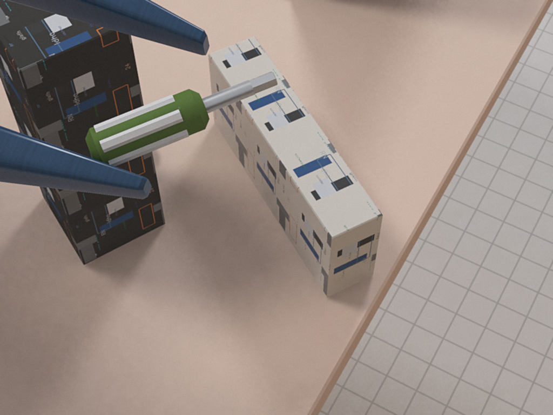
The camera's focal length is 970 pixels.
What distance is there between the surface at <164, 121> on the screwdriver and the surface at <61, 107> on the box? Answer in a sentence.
The Euclidean distance from the surface at <164, 121> on the screwdriver to the surface at <61, 107> on the box measures 21.8 centimetres.

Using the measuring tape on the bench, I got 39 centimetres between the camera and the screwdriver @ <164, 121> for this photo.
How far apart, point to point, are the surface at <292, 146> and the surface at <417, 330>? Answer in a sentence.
Between the surface at <292, 146> and the surface at <417, 330>, the distance is 91.9 centimetres.

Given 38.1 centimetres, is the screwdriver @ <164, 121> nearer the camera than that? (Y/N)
N

